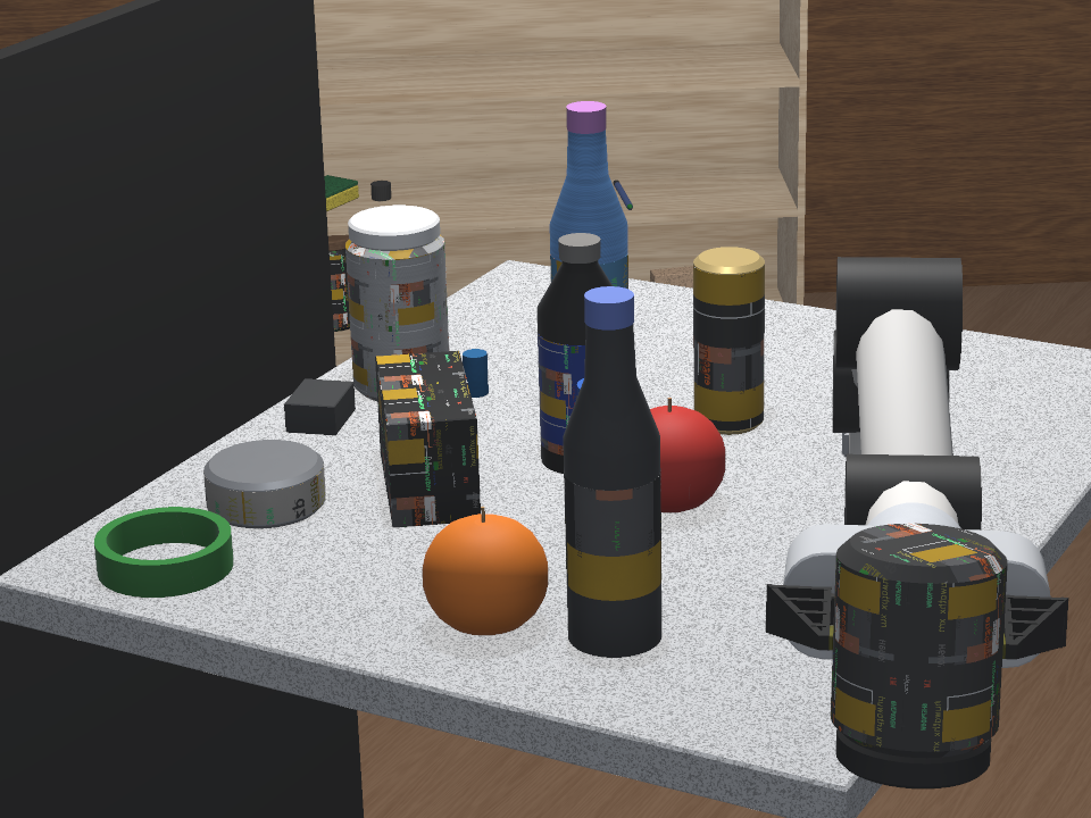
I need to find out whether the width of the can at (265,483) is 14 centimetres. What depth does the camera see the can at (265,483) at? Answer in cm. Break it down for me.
Real span ≈ 8.4 cm
Opposite edges: (204, 487), (324, 480)
Span in pixels = √((324 − 204)² + (487 − 480)²) = 120 px
Focal length ≈ 2550 px
Distance = focal length × real span / span in pixels = 2550 × 8.4 / 120 = 178.5 cm
